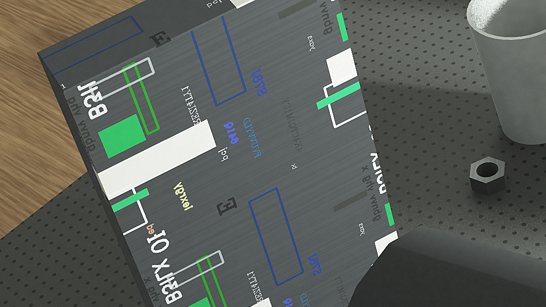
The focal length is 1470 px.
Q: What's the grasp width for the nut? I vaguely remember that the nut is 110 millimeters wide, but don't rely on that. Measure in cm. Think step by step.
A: Depth ≈ 109.9 cm
Edges: (469, 176), (506, 176)
Apparent size = 506 − 469 = 37 px
Actual size = depth × apparent size ÷ focal length = 109.9 × 37 ÷ 1470 = 2.8 cm
